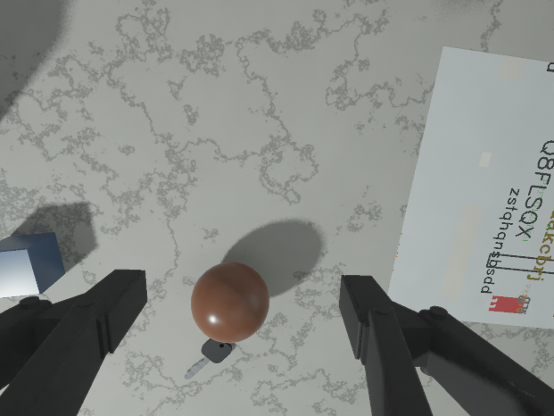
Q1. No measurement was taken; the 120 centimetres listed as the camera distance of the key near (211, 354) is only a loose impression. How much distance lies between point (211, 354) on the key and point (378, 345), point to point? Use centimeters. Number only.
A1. 25

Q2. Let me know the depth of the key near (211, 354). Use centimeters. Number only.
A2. 30.3

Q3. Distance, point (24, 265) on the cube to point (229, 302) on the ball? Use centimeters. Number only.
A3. 14

